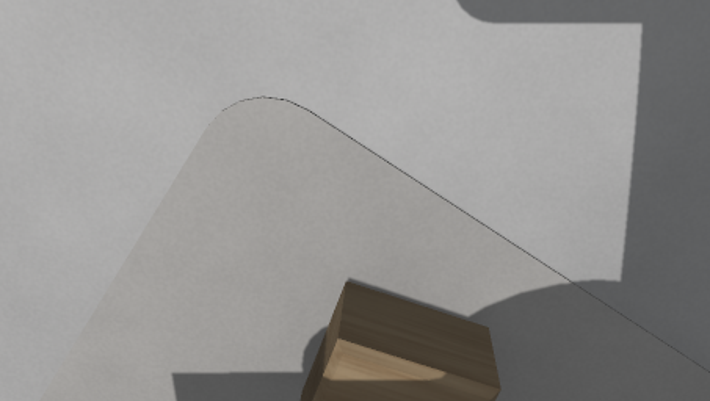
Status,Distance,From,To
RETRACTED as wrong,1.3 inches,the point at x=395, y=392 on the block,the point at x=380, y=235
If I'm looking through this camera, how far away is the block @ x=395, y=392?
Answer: About 4.6 inches.
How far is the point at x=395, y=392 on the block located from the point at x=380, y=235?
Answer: About 1.1 inches.
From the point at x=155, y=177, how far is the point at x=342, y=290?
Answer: About 1.5 inches.
